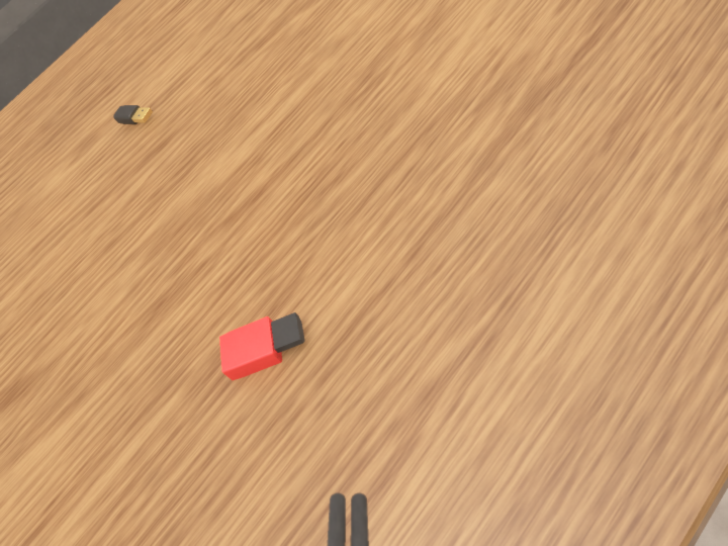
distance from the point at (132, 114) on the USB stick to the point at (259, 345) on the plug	0.268 meters.
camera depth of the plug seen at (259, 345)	0.332 meters.
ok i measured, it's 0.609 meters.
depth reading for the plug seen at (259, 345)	0.609 meters.
